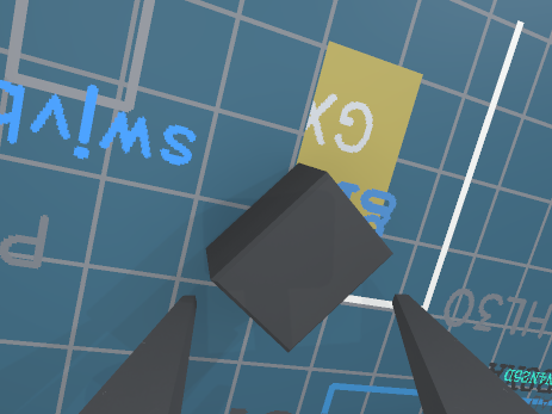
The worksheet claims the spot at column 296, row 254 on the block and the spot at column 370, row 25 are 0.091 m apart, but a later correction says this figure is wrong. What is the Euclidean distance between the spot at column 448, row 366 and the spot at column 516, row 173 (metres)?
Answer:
0.117 m
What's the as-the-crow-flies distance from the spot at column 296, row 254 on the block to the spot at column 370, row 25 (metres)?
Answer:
0.097 m
